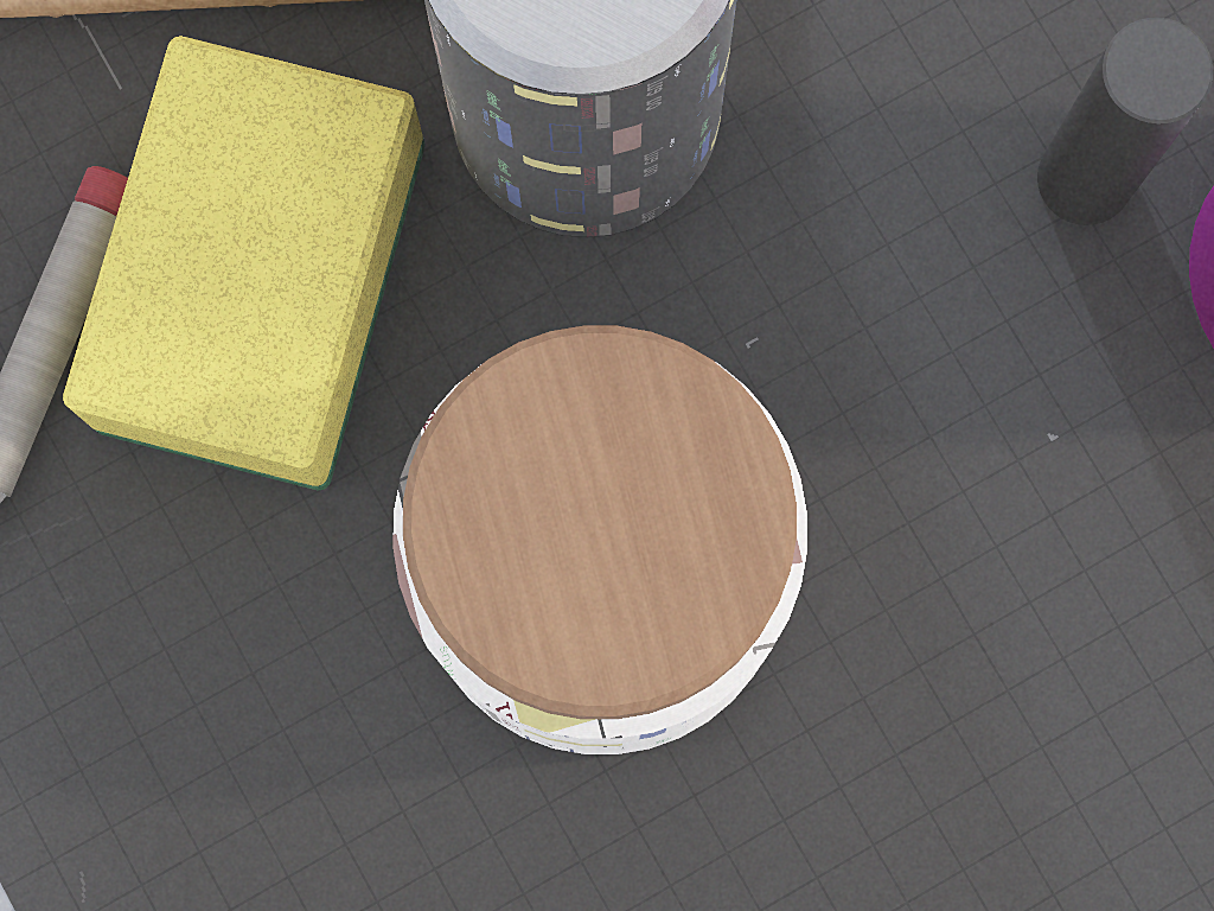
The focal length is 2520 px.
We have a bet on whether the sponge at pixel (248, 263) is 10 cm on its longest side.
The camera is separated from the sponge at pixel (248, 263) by 58 cm.
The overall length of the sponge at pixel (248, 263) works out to 9 cm.
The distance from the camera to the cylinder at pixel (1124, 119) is 54 cm.
